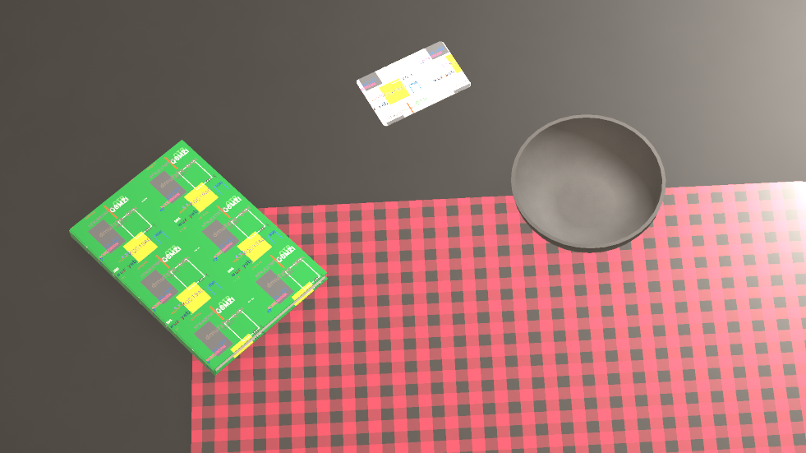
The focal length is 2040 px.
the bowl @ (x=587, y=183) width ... 0.13 m
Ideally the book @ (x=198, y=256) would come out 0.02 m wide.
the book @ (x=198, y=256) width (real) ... 0.13 m
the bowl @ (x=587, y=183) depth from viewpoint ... 1.72 m
